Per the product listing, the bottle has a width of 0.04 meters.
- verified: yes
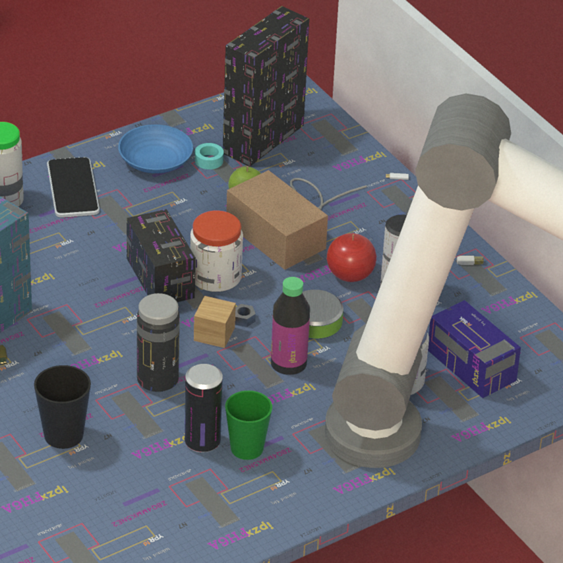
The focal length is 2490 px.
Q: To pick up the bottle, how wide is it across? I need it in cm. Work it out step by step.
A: Actual size ≈ 4.0 cm (as stated)
No estimate is needed, so the answer is 4.0 cm.
